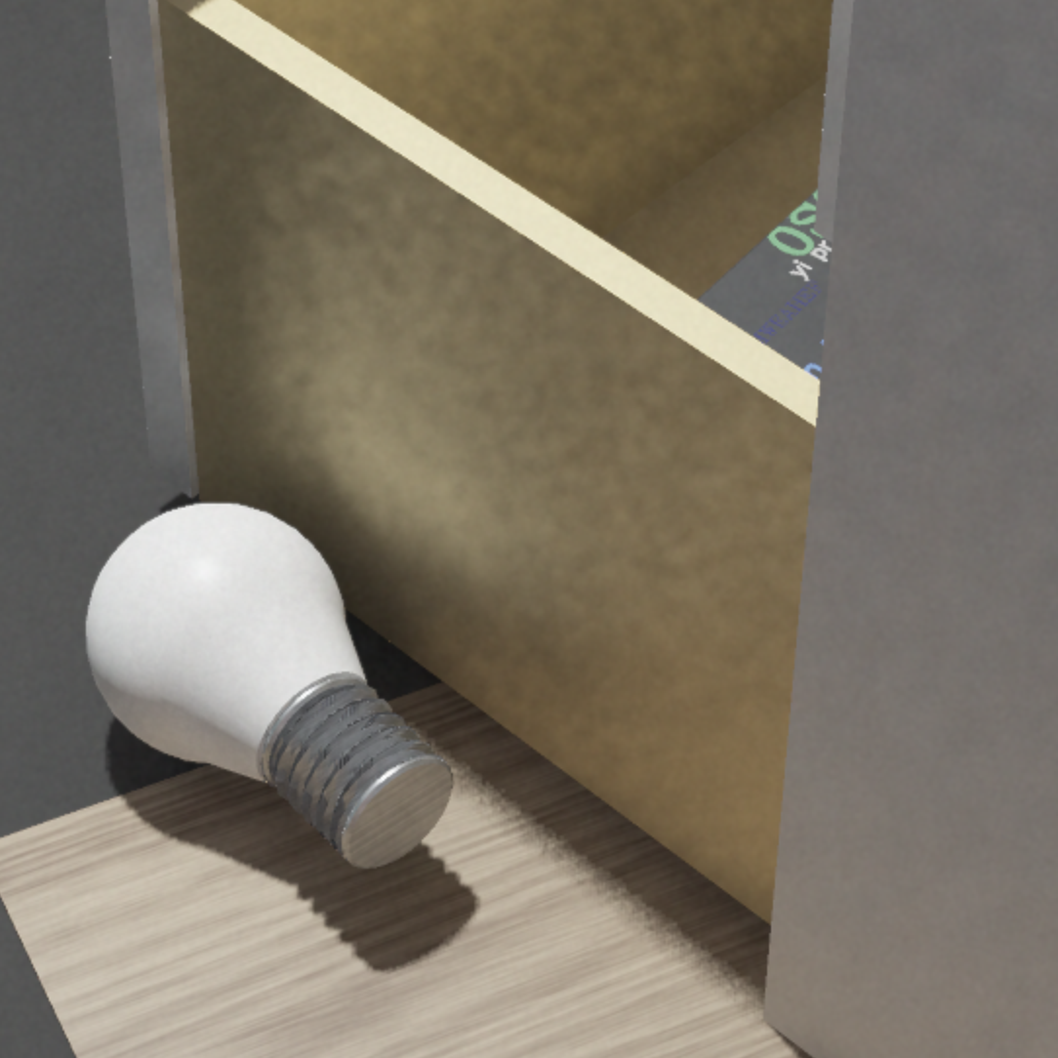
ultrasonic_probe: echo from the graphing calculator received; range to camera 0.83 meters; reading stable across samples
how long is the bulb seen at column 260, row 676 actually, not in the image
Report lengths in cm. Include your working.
Distance ~ 69.7 cm
Edges: (104, 567), (452, 772)
Span in the image = sqrt((452 - 104)**2 + (772 - 567)**2) = 404 px
Focal length ~ 3840 px
Actual span = distance * span in the image / focal length = 69.7 * 404 / 3840 = 7.3 cm
